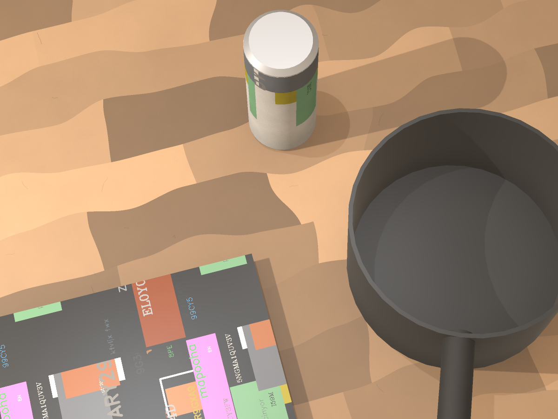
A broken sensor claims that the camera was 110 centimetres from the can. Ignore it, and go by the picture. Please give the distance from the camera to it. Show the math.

Actual size ≈ 5.2 cm
Edges: (245, 79), (317, 79)
Size in pixels = 317 - 245 = 72 px
Focal length ≈ 1310 px
Distance = focal length · actual size / size in pixels = 1310 · 5.2 / 72 = 94.6 cm
